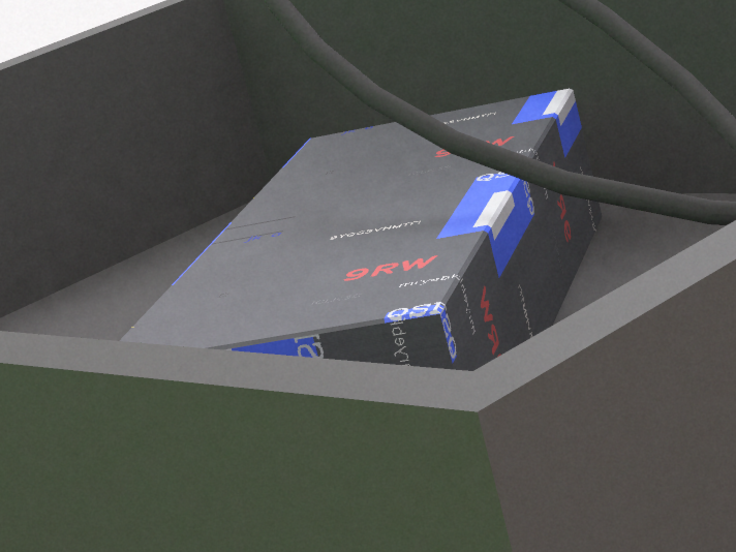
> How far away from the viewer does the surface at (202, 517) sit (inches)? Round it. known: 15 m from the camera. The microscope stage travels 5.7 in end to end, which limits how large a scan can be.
About 15 in, going by the photo. Is 15 m a typo?
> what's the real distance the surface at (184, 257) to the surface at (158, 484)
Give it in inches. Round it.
14 in.
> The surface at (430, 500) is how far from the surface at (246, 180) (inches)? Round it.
18 in.
